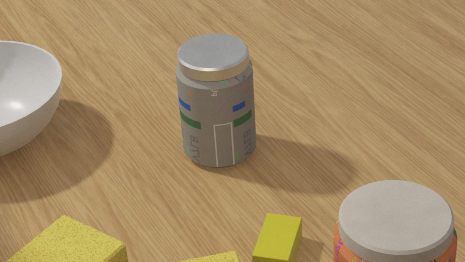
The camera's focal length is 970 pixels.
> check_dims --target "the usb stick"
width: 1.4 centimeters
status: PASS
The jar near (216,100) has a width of 7.2 centimeters.
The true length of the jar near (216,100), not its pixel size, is 13 centimeters.
